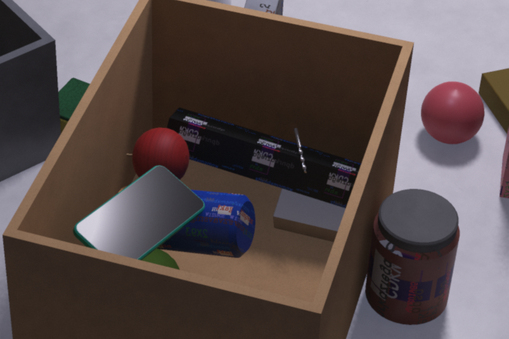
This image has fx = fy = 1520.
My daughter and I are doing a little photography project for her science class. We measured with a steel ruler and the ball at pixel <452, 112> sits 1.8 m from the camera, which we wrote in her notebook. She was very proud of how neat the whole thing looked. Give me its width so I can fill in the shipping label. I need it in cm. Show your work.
Distance from the camera = 180.0 cm (your figure)
Opposite edges: (430, 134), (474, 91)
Apparent size = √((474 − 430)² + (134 − 91)²) = 62 px
Real size = distance from the camera × apparent size ÷ focal length = 180.0 × 62 ÷ 1520 = 7.3 cm
